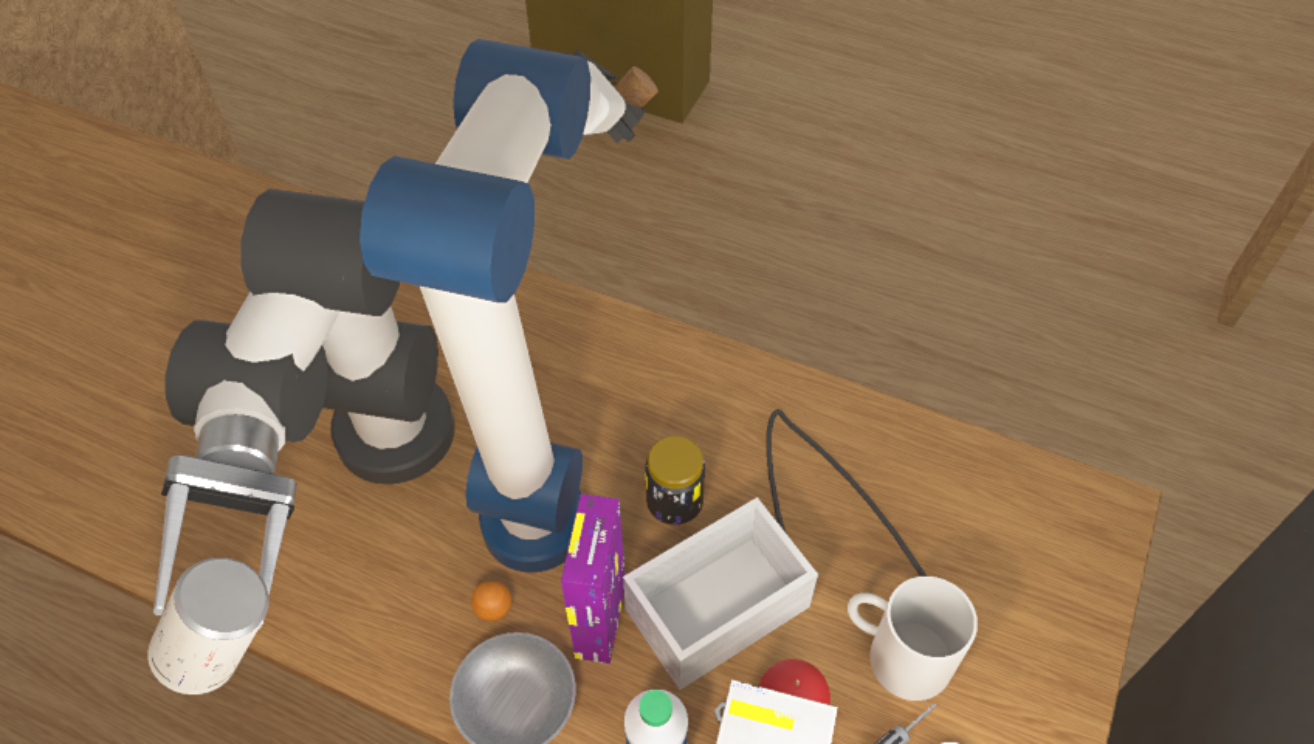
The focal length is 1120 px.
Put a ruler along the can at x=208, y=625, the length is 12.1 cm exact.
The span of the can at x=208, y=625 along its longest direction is 12.1 cm.
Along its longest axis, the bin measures 17.8 cm.
